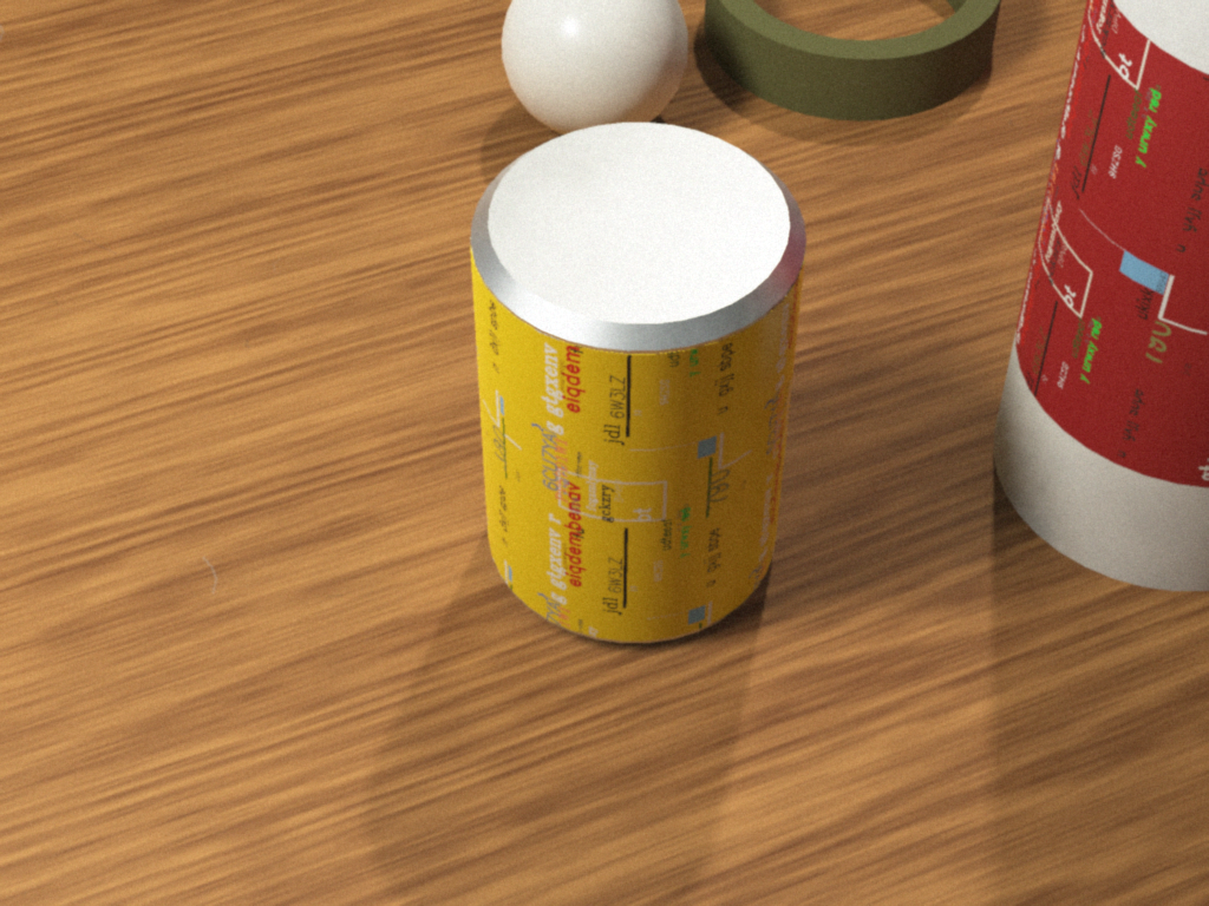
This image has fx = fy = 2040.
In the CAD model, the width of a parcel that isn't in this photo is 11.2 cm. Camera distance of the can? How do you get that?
Actual size ≈ 7.1 cm
Edge pixels: (478, 382), (791, 382)
Size in pixels = 791 − 478 = 313 px
Depth = focal length × actual size / size in pixels = 2040 × 7.1 / 313 = 46.3 cm
